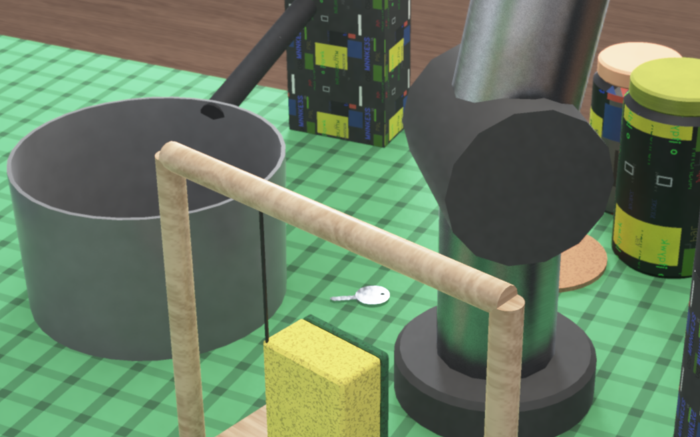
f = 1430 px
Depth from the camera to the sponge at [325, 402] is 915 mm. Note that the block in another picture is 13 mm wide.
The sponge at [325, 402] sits 915 mm from the camera.
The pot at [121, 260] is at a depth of 1157 mm.
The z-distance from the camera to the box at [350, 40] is 1513 mm.
